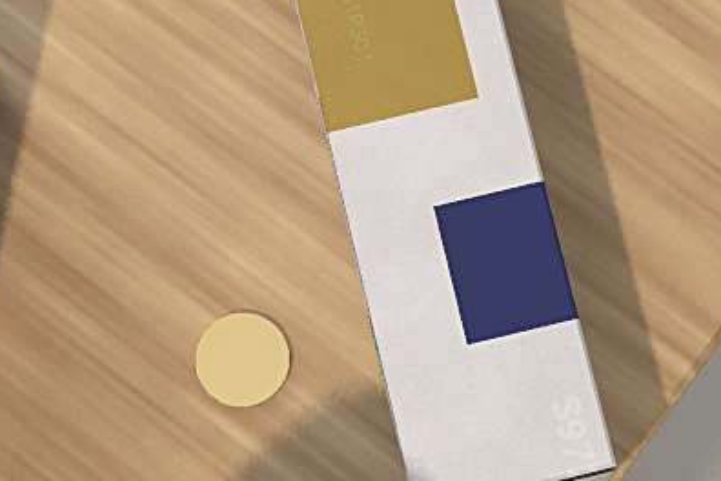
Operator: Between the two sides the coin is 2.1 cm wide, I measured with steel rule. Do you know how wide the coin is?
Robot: 2.1 cm
